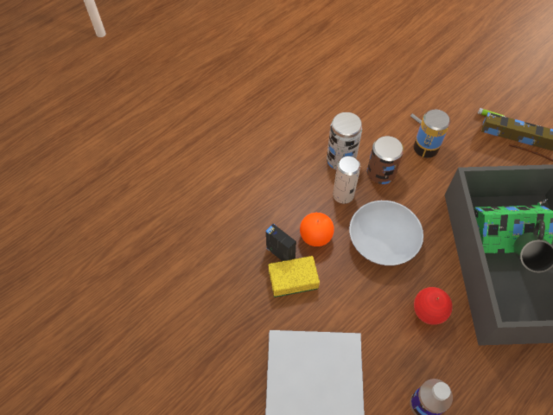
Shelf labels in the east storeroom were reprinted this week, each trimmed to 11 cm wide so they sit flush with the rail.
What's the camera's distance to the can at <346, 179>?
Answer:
It's 123.2 cm away.
